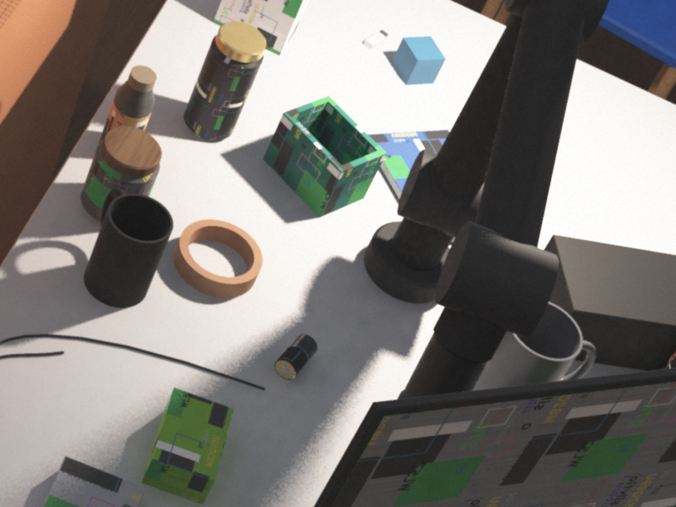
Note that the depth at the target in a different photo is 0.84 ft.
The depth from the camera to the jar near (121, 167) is 6 ft.
